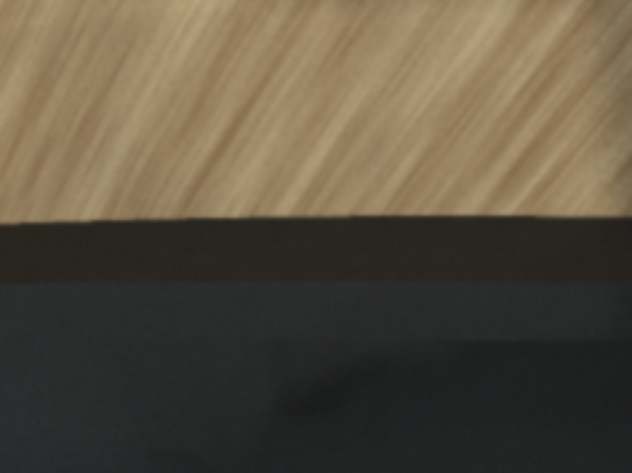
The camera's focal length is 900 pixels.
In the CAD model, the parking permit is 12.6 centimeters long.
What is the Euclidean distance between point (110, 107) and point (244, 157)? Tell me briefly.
1.6 centimeters

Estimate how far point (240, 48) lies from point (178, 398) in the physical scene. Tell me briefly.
I'd say 4.2 centimeters.

